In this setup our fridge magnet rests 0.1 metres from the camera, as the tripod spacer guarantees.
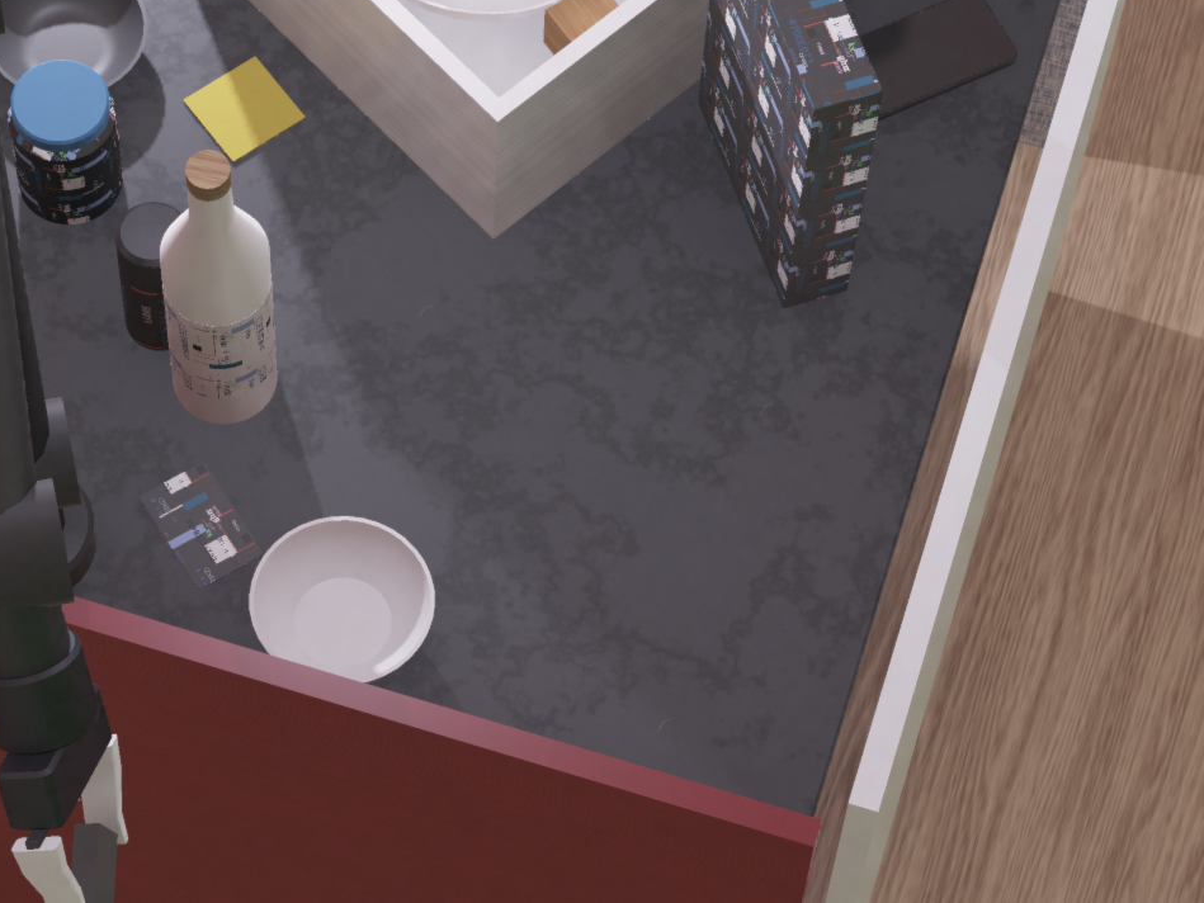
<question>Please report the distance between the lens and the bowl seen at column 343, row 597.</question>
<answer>3.12 metres</answer>
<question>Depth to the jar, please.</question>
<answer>3.16 metres</answer>
